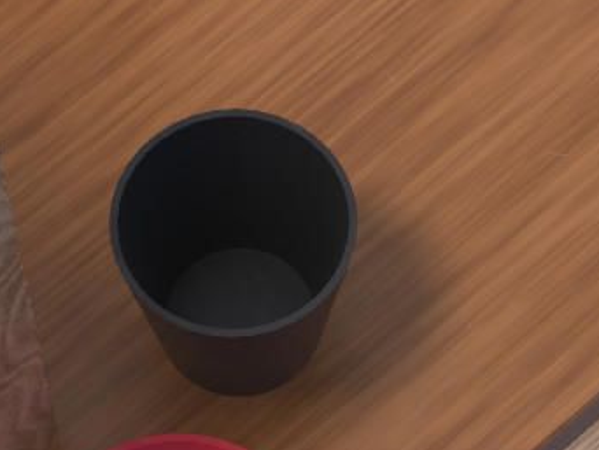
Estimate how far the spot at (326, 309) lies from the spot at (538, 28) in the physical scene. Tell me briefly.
My estimate is 0.19 metres.

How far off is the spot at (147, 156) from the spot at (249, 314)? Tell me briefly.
Roughly 0.1 metres.

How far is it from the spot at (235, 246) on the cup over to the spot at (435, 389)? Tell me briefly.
About 0.1 metres, straight-line.

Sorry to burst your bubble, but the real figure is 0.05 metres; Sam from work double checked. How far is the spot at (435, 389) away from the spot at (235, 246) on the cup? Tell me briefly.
That's given as 0.05 metres.

